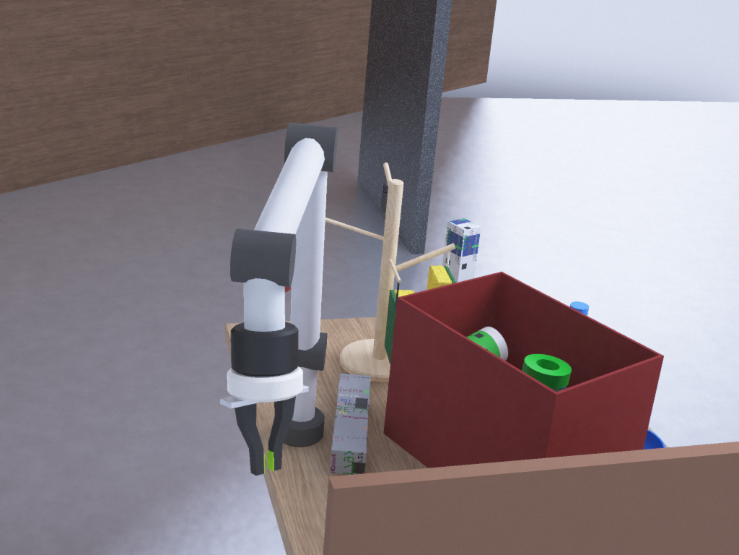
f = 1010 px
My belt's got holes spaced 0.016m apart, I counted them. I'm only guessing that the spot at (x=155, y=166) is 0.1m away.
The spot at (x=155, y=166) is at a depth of 4.55m.
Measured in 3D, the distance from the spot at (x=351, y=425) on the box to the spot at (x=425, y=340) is 0.17m.
